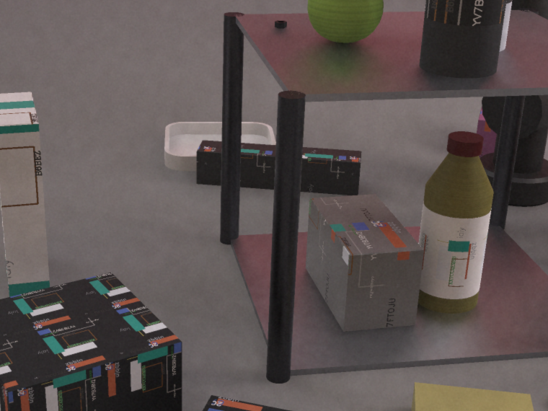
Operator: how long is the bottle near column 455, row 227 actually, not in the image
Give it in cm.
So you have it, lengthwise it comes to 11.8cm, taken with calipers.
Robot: 11.8 centimetres.
